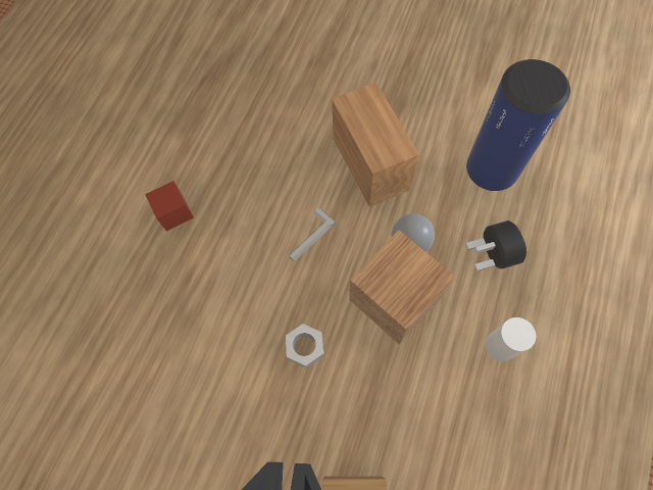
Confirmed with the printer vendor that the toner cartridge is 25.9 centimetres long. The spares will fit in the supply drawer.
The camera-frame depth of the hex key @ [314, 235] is 49.6 centimetres.
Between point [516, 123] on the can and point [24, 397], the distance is 48.1 centimetres.
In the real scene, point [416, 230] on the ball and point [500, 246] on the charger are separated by 7.6 centimetres, point to point.
